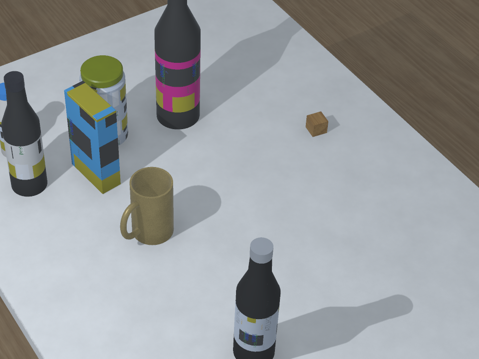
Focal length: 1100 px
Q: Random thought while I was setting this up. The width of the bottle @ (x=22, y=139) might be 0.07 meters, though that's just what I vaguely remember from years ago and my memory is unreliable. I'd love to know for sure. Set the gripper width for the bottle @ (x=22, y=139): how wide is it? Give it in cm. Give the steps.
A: Distance ~ 171.4 cm
Edges: (3, 136), (40, 130)
Size in pixels = sqrt((40 - 3)**2 + (136 - 130)**2) = 37 px
Actual size = distance * size in pixels / focal length = 171.4 * 37 / 1100 = 5.8 cm
